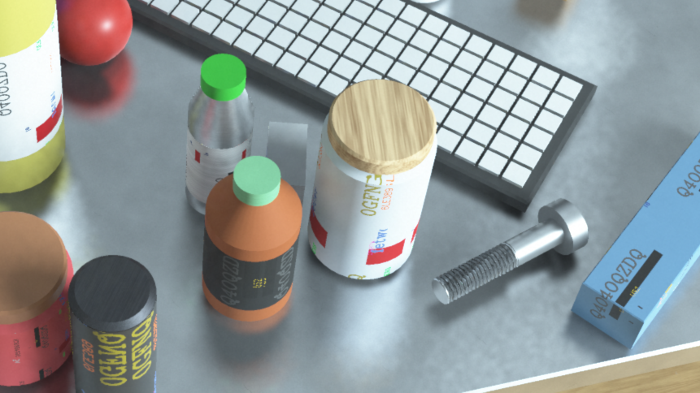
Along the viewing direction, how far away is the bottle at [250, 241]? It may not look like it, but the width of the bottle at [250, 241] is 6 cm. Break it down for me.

Physical span ≈ 6.0 cm (your figure)
Edges: (204, 233), (297, 243)
Span in the image = √((297 − 204)² + (243 − 233)²) = 94 px
Focal length ≈ 1550 px
Depth = focal length × physical span / span in the image = 1550 × 6.0 / 94 = 98.9 cm
